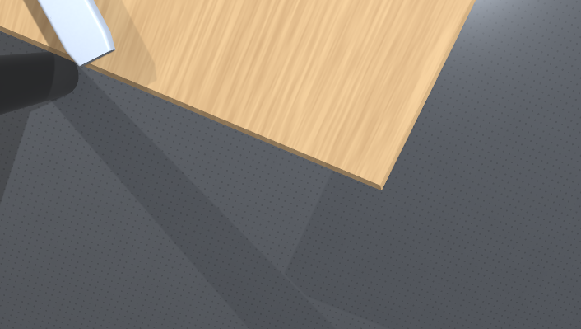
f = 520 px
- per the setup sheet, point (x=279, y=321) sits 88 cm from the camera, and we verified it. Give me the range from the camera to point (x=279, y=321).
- 88 cm.
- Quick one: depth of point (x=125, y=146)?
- 79.6 cm.
